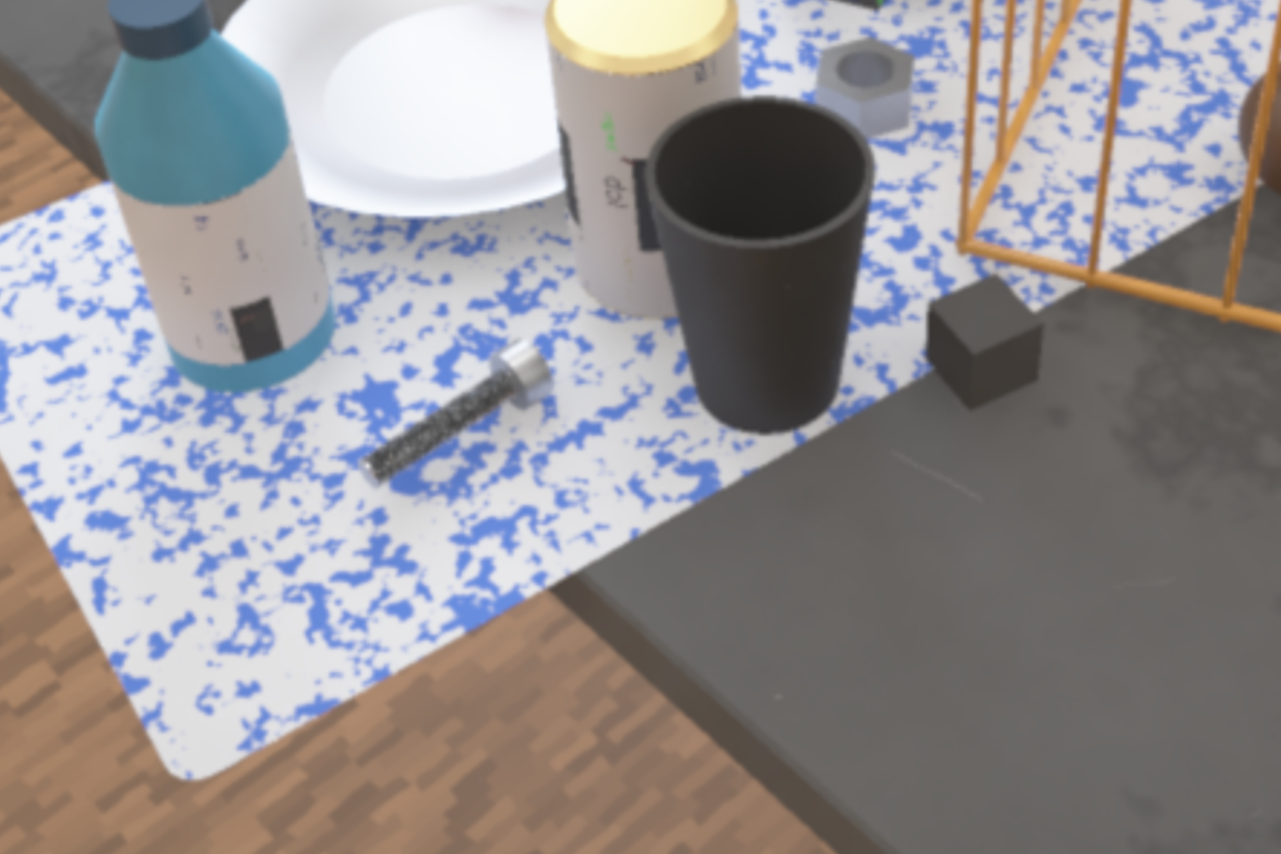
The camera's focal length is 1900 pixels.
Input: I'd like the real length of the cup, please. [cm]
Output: 11 cm
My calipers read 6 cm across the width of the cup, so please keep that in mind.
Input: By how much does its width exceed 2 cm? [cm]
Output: 4 cm
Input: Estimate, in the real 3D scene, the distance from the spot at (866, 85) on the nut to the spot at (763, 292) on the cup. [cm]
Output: 20 cm
